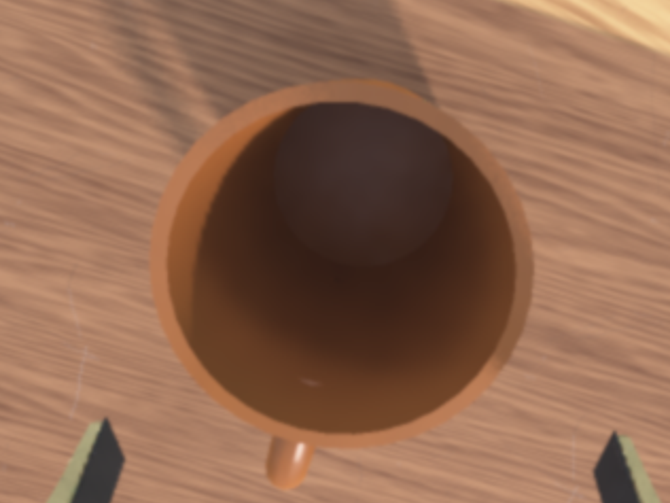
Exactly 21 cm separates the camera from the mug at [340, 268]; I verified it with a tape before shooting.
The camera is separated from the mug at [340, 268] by 21 cm.
